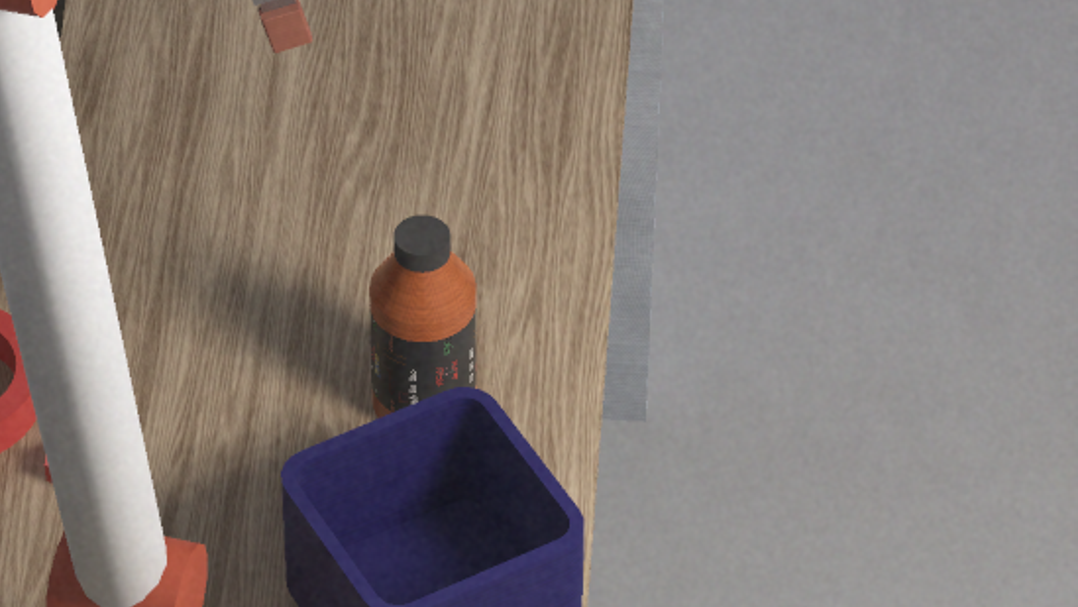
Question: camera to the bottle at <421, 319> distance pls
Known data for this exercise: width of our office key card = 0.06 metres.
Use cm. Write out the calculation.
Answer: Physical span ~ 5.7 cm
Opposite edges: (369, 317), (475, 314)
Span in the image = sqrt((475 - 369)**2 + (317 - 314)**2) = 106 px
Focal length ~ 4400 px
Depth = focal length * physical span / span in the image = 4400 * 5.7 / 106 = 236.6 cm
